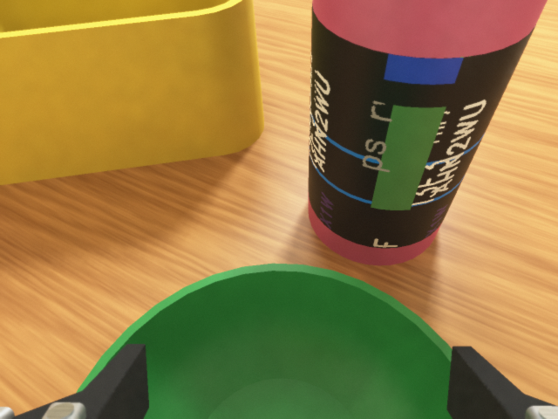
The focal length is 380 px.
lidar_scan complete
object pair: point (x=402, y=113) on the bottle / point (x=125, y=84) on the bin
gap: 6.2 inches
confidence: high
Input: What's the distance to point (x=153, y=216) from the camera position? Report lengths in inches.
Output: 9.2 inches
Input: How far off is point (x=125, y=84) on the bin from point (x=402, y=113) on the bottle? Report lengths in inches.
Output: 6.2 inches
